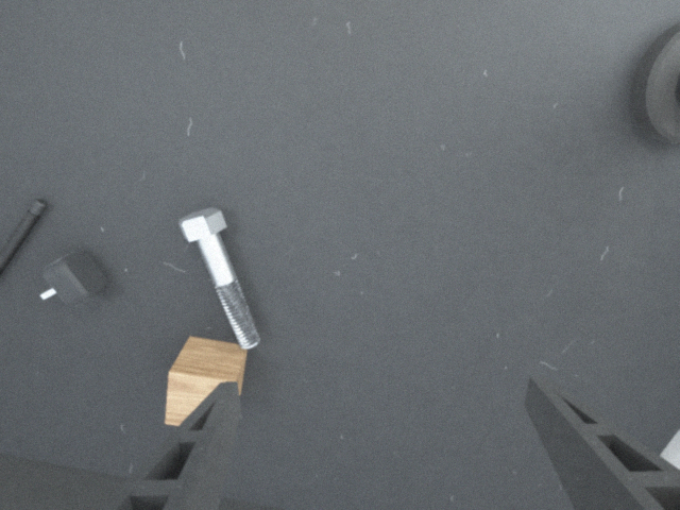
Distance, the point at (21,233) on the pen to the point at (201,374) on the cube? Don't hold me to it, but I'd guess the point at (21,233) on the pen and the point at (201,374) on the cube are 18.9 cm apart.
18.6 cm
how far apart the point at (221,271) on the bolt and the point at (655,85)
35.2 cm
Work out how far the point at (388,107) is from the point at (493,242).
14.6 cm
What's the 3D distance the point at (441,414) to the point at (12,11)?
49.2 cm
